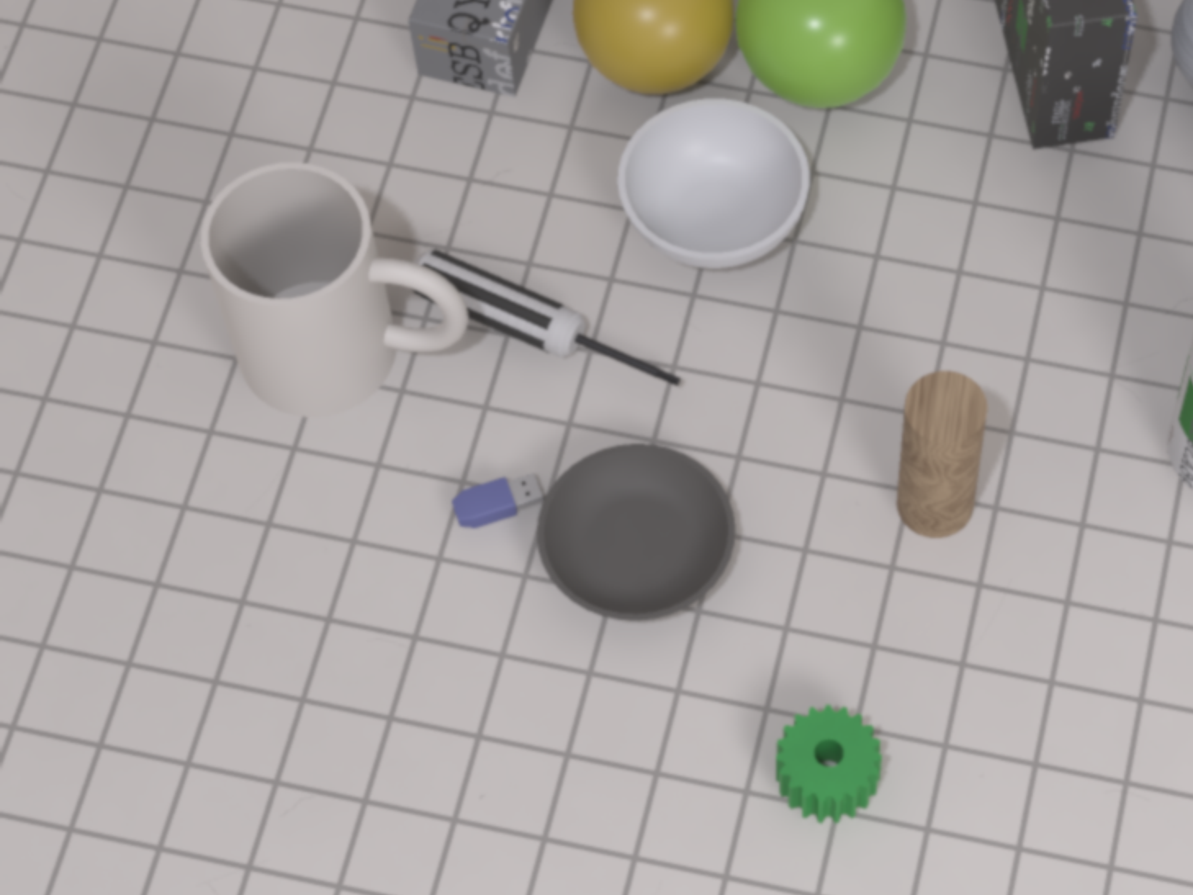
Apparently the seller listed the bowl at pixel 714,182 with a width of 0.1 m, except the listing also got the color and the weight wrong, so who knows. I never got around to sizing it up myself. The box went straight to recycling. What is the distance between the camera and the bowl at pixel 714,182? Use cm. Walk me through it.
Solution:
True size: about 8.1 cm
Edges: (619, 183), (807, 183)
Size in pixels = 807 - 619 = 188 px
Focal length: about 2870 px
Depth = focal length * true size / size in pixels = 2870 * 8.1 / 188 = 123.7 cm
